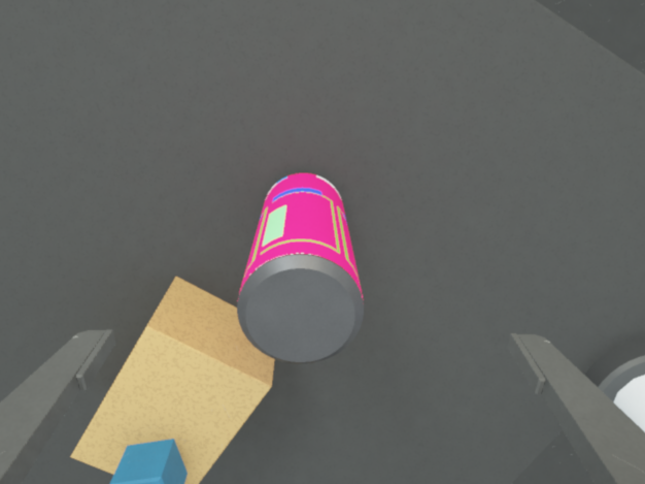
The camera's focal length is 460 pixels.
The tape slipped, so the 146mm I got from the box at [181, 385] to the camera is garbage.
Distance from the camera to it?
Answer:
About 287mm from the camera.
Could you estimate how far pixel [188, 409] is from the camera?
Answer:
Maybe 294mm.
